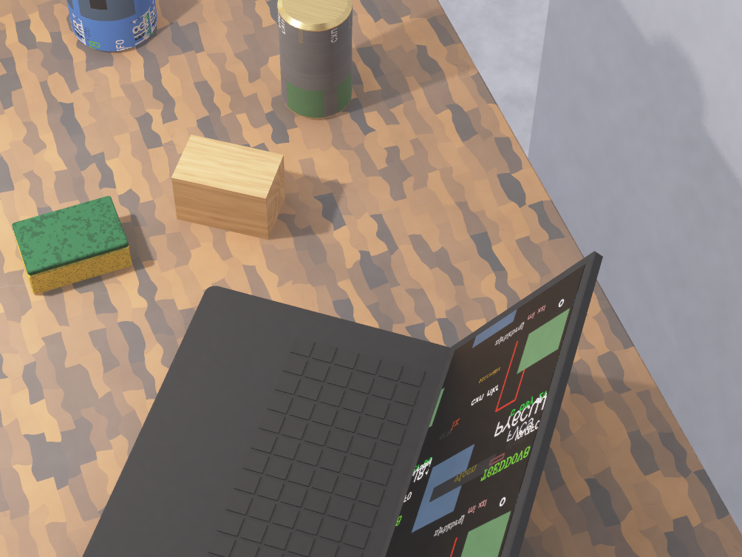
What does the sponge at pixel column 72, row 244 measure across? 0.3 feet
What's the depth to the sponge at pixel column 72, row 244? 4.5 feet
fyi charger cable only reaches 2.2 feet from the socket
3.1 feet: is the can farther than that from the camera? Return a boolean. true
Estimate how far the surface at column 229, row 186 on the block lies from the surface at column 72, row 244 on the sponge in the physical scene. 0.5 feet
